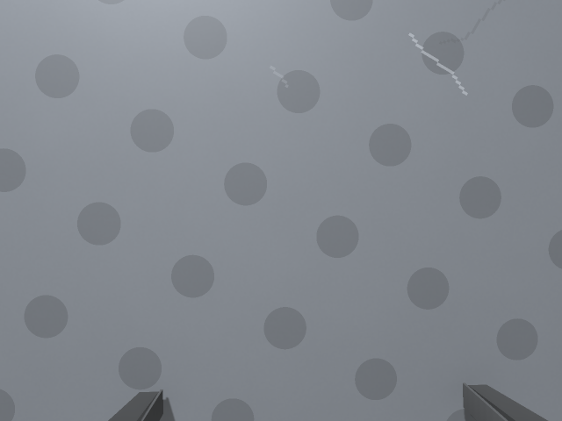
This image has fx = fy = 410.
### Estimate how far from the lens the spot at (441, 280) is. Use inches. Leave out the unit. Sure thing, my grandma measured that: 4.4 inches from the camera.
4.4

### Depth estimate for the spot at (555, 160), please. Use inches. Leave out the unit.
4.4

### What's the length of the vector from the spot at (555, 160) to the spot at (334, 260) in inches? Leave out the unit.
2.6

